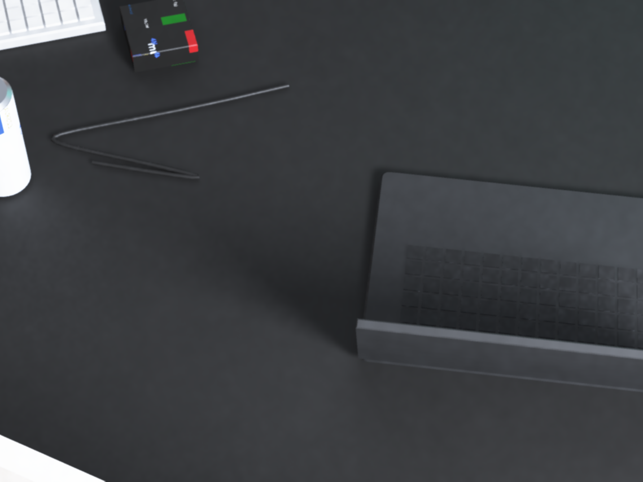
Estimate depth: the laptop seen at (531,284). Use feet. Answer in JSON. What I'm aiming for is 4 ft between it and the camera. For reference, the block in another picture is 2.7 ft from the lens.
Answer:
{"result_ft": 4.8}
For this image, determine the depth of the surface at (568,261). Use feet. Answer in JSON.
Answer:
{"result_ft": 4.8}
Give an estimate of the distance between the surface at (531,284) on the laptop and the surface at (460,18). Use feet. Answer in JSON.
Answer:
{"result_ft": 1.2}
